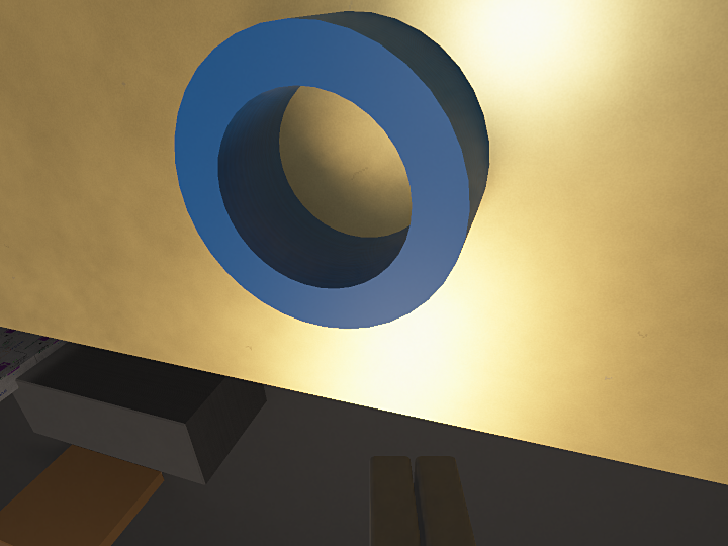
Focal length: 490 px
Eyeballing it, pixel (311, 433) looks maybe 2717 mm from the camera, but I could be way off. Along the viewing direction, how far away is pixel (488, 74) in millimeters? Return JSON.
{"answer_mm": 180}
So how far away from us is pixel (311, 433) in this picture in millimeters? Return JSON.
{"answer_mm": 1698}
